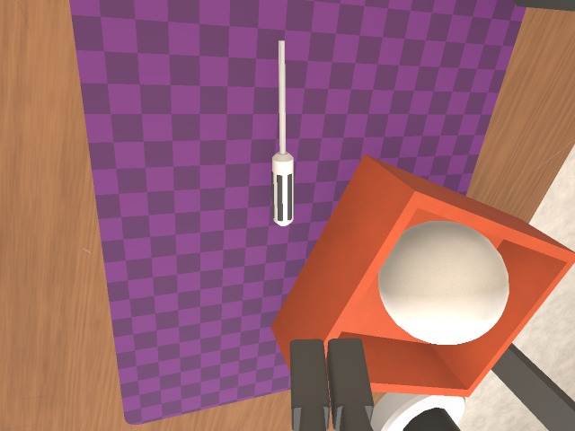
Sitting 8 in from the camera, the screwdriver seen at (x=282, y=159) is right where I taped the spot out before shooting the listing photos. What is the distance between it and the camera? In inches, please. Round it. It's 8 in away.
